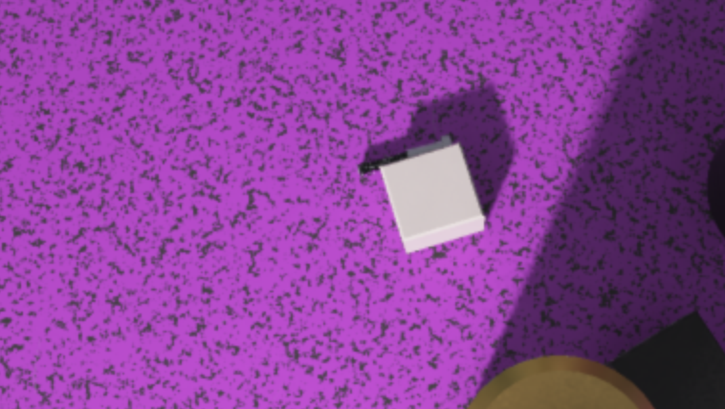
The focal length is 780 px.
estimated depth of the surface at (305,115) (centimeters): 35.5
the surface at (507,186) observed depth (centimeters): 33.3
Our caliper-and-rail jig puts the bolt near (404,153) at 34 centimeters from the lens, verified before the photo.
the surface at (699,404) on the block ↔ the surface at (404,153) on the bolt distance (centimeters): 15.9
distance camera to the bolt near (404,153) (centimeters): 34
